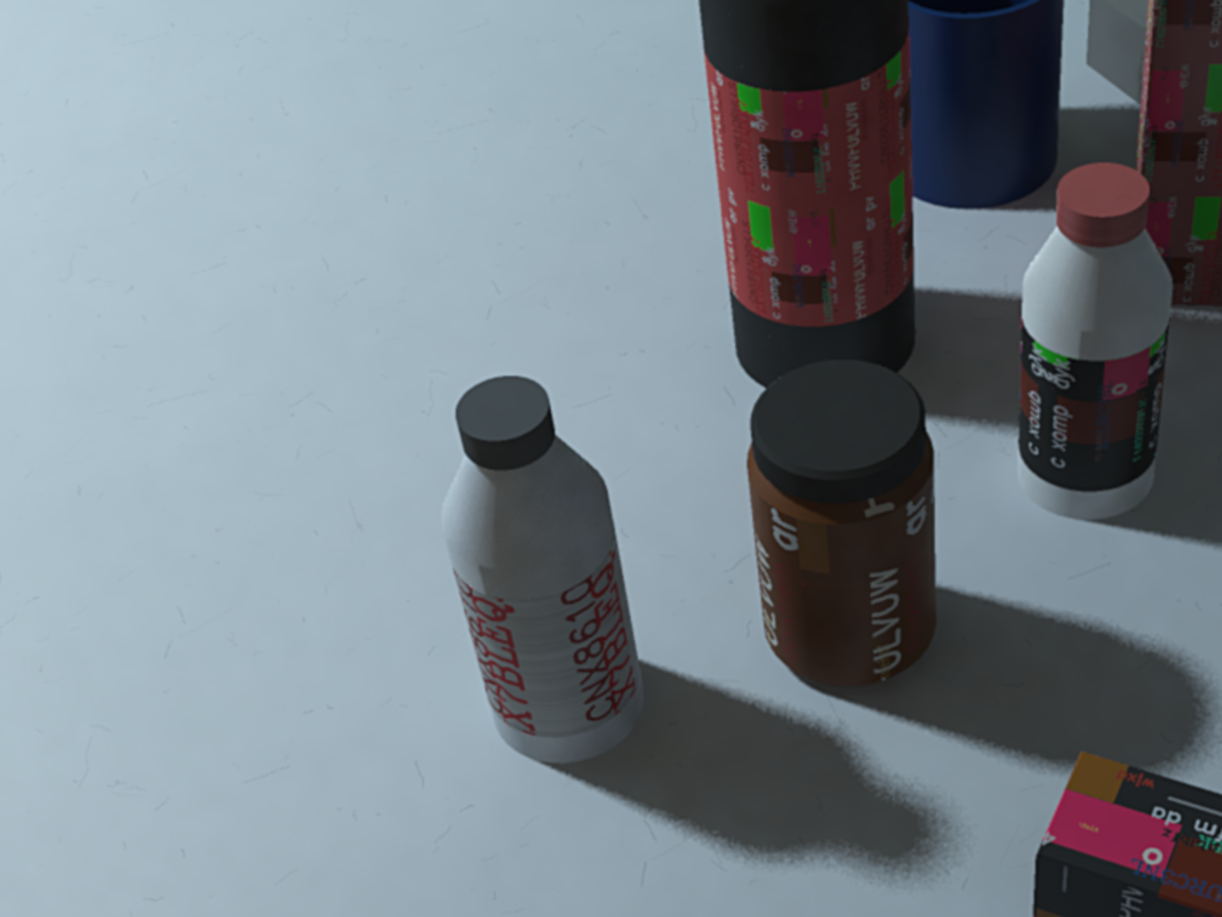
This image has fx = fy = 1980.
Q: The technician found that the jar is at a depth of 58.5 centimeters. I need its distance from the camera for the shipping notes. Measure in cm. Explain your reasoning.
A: Distance from the camera = 58.5 cm (from the question)
So the depth is 58.5 cm.
